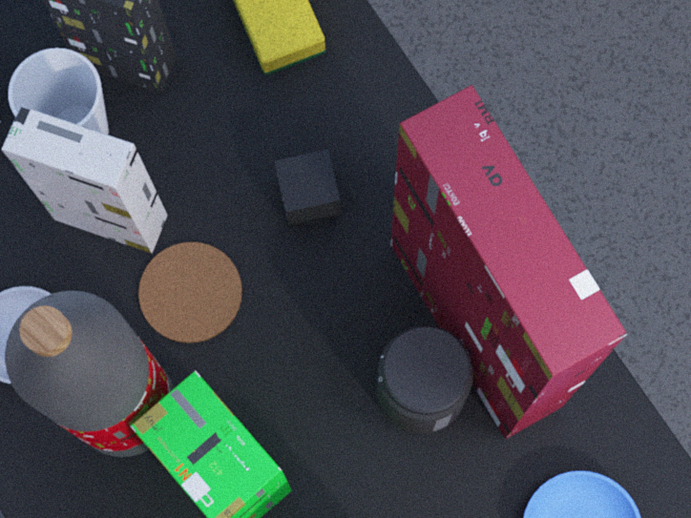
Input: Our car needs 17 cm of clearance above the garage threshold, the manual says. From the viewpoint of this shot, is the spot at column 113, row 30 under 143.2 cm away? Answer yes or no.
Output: Yes.
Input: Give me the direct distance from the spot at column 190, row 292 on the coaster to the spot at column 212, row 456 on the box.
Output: 22.3 cm.
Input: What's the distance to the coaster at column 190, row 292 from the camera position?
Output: 120.7 cm.
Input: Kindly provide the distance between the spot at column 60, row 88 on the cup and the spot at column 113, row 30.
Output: 10.3 cm.
